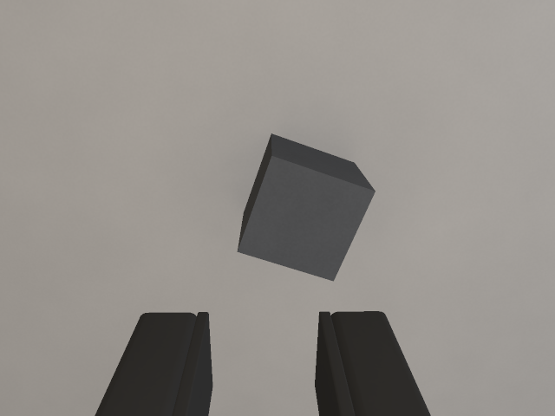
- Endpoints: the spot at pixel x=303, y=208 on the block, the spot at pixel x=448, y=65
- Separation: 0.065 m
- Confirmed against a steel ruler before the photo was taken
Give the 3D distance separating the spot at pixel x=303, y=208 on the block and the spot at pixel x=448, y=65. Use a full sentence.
The straight-line distance between the spot at pixel x=303, y=208 on the block and the spot at pixel x=448, y=65 is 0.065 m.
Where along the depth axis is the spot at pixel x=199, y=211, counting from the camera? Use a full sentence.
The camera is separated from the spot at pixel x=199, y=211 by 0.143 m.
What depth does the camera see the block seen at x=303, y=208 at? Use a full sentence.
In camera coordinates, the block seen at x=303, y=208 has a depth of 0.111 m.
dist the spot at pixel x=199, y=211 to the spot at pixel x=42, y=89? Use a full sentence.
A string stretched from the spot at pixel x=199, y=211 to the spot at pixel x=42, y=89 would measure 0.061 m.
